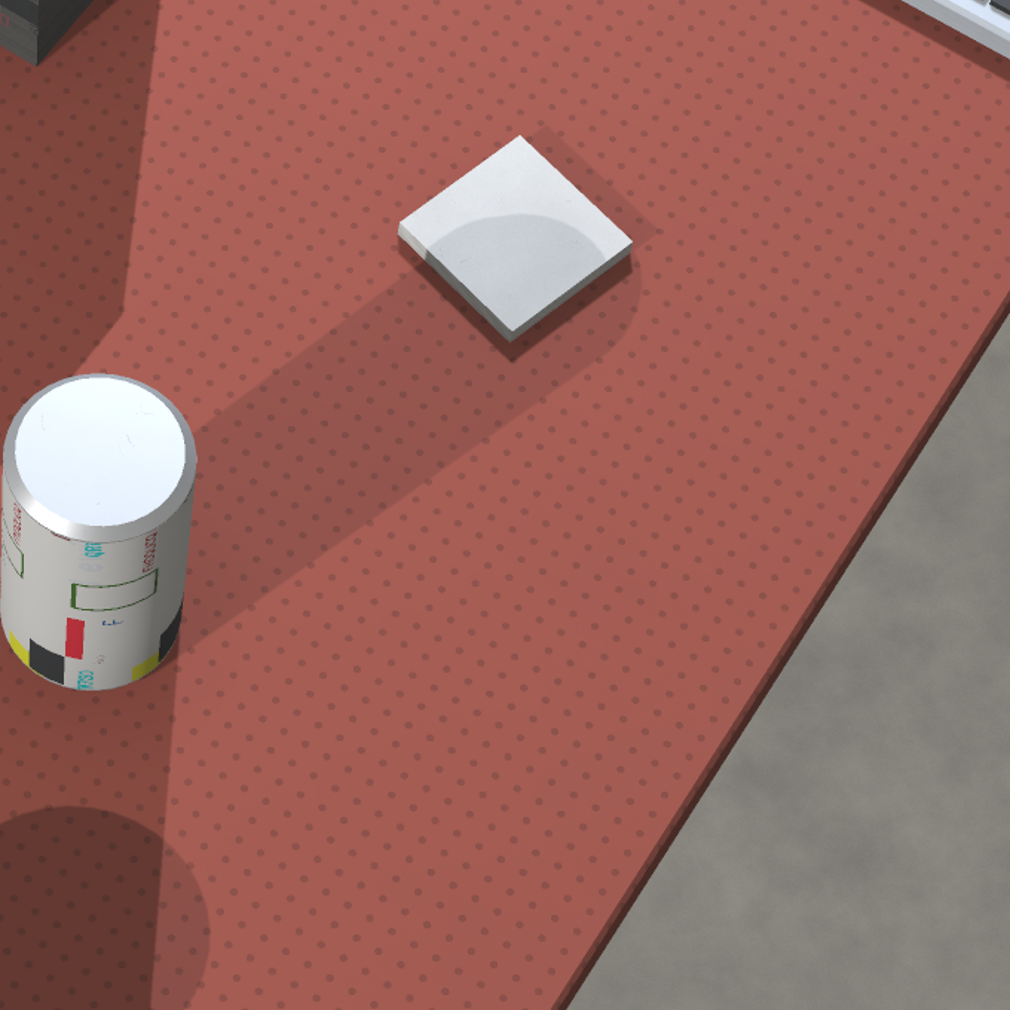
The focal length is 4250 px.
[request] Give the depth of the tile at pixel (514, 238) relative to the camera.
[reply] 1.62 metres
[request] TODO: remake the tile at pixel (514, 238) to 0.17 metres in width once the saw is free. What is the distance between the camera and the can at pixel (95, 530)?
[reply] 1.43 metres
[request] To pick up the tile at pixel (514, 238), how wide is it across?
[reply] 0.06 metres
